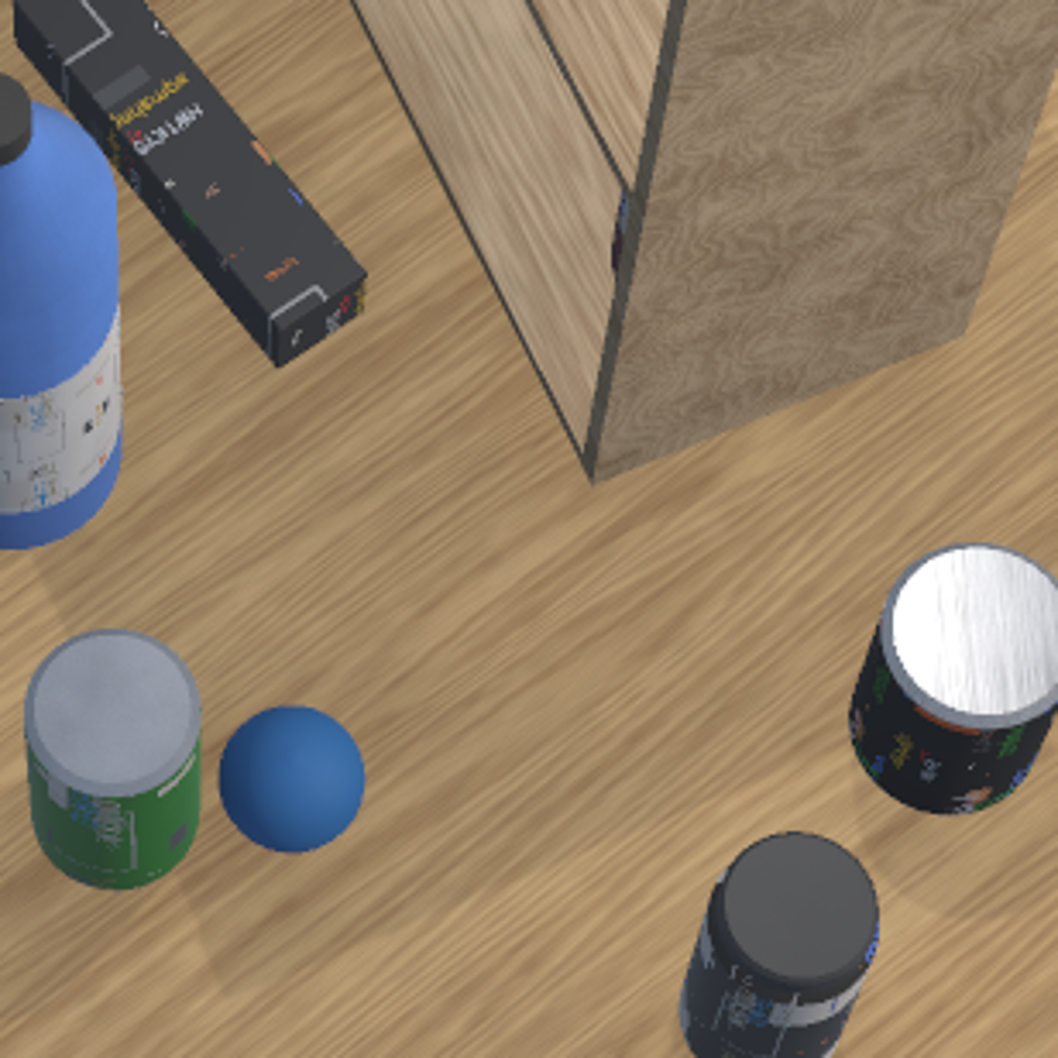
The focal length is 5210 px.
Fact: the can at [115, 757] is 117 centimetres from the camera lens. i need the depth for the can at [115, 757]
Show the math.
Depth = 117.0 cm (as stated)
Answer: 117.0 cm
